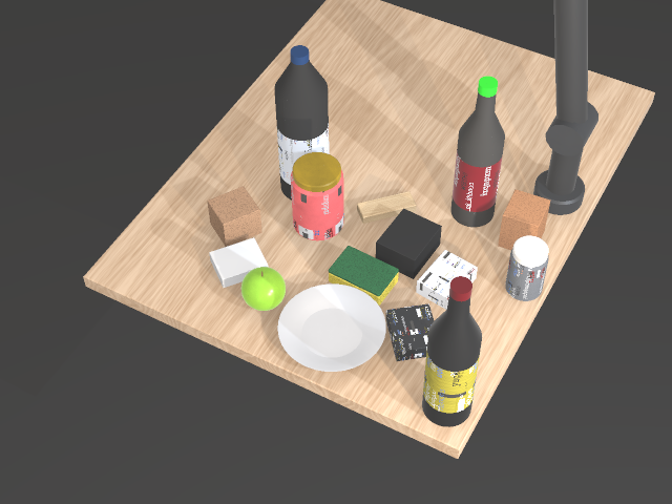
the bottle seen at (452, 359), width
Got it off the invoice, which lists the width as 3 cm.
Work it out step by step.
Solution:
Actual size ≈ 3.0 cm (your figure)
Answer: 3.0 cm
